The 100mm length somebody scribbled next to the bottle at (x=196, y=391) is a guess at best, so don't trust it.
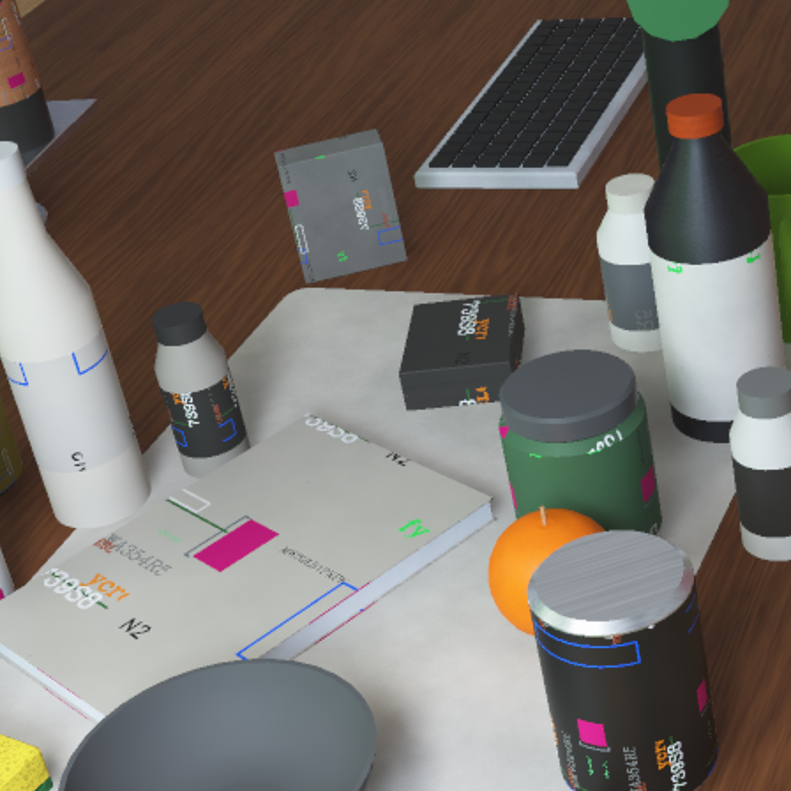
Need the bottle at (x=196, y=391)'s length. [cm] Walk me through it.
Distance from the camera ≈ 118.5 cm
Opposite edges: (173, 304), (219, 467)
Size in the image = √((219 - 173)² + (467 - 304)²) = 169 px
Focal length ≈ 1980 px
Physical size = distance from the camera · size in the image / focal length = 118.5 · 169 / 1980 = 10.1 cm
